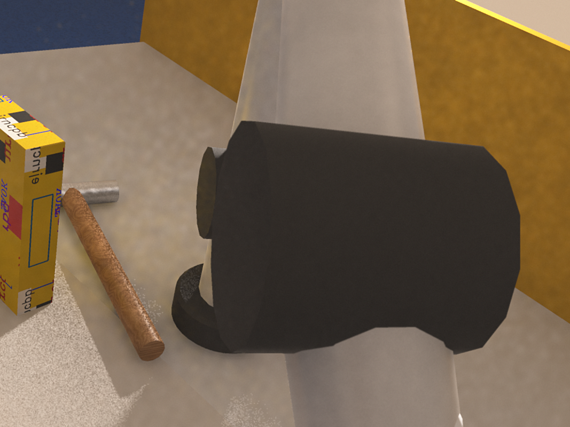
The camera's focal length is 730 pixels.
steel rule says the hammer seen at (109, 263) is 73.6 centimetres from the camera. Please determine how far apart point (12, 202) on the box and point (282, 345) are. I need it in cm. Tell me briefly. I get 45.1 centimetres.
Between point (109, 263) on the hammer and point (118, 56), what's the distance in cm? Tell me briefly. Straight line: 61.7 centimetres.
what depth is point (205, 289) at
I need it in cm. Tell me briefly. 70.2 centimetres from the camera.
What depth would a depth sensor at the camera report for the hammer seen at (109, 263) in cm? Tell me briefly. Using the given value, 73.6 centimetres.
